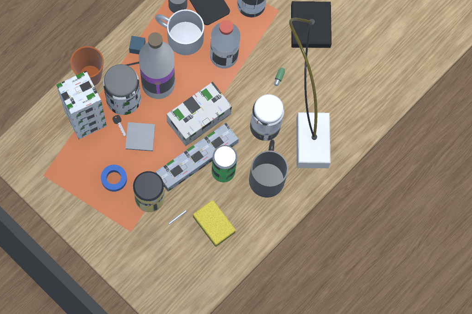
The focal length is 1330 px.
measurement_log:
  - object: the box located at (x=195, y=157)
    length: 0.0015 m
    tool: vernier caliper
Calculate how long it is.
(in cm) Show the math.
0.0015 m can't be right, so I'll go by the picture.
Distance from the camera: about 294.5 cm
Edge pixels: (163, 180), (232, 132)
Apparent span = sqrt((232 - 163)^2 + (180 - 132)^2) = 84 px
Real span = distance from the camera * apparent span / focal length = 294.5 * 84 / 1330 = 18.6 cm
